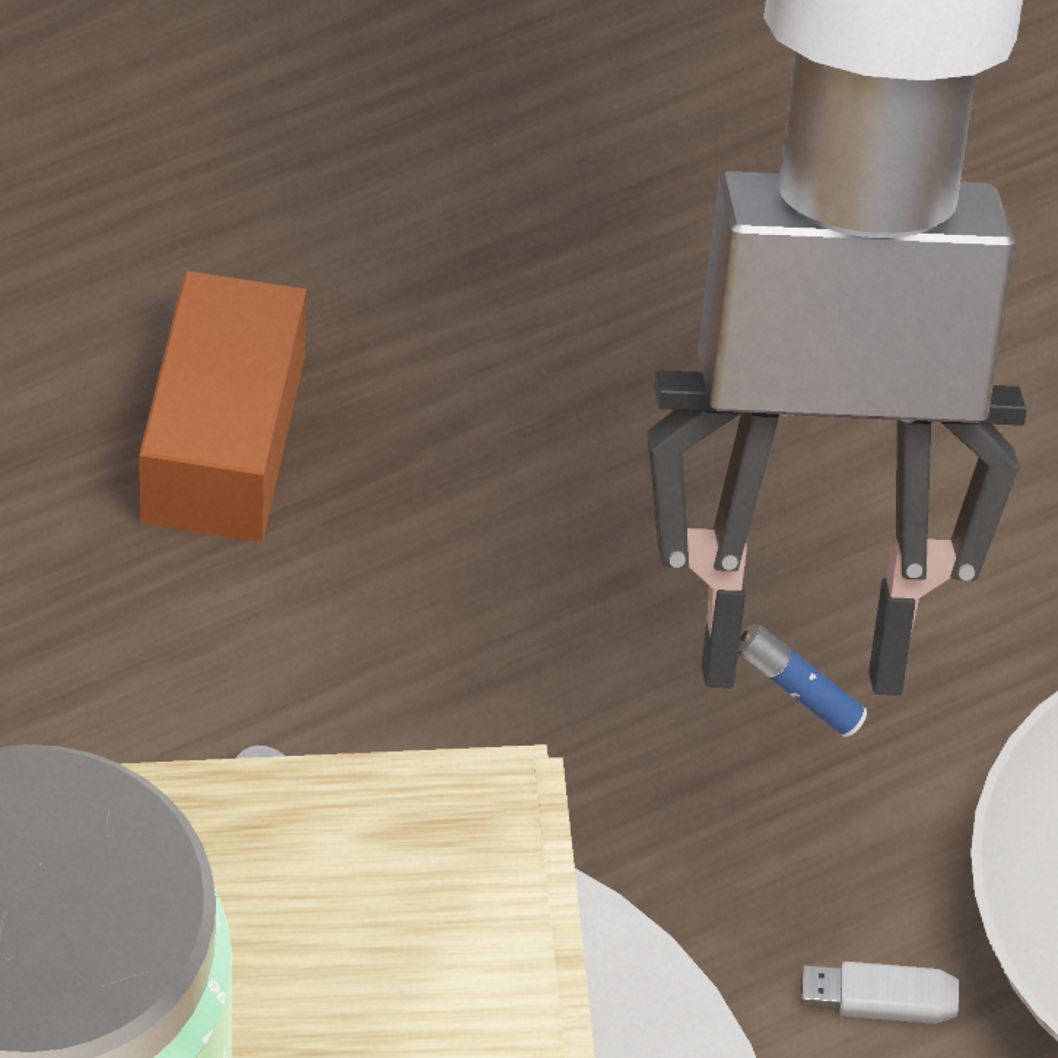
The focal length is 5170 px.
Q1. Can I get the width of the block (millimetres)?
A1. About 45 mm.

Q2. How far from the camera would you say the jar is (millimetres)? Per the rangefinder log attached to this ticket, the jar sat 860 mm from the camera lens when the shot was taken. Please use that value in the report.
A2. 860 mm.

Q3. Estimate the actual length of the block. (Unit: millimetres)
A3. About 85 mm.

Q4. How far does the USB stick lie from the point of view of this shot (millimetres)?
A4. About 1593 mm.

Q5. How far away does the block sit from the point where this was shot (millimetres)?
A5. About 1685 mm.

